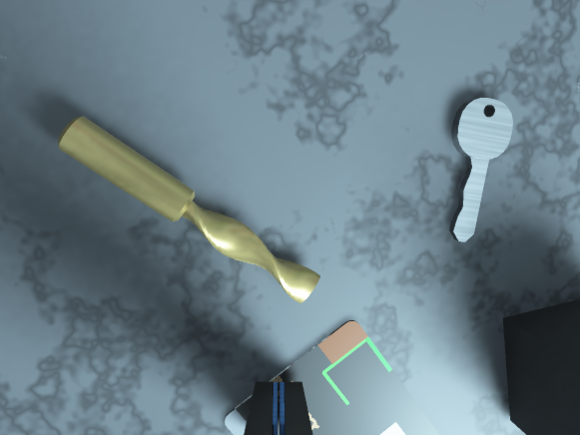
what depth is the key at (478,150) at 0.141 m or so.
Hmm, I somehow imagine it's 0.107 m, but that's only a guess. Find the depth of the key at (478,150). The camera is 0.141 m from the key at (478,150).
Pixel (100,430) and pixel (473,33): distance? Somewhere around 0.169 m.
